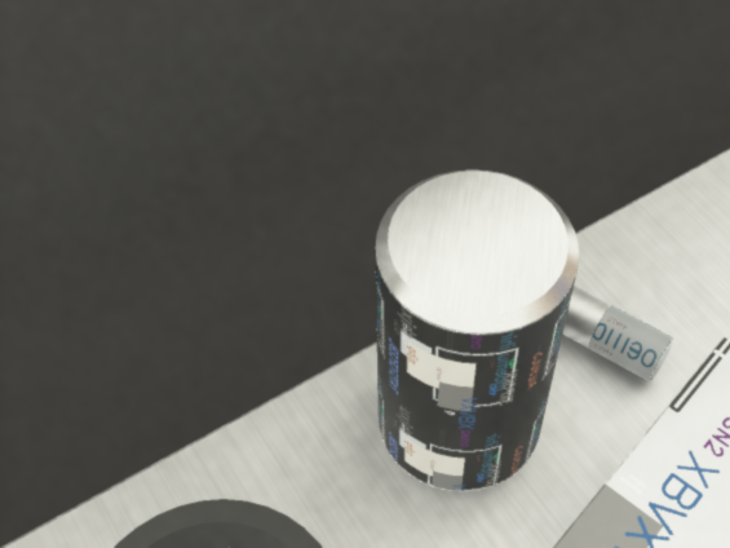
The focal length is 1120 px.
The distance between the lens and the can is 34 cm.
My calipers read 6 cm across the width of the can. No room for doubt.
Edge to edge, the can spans 6 cm.
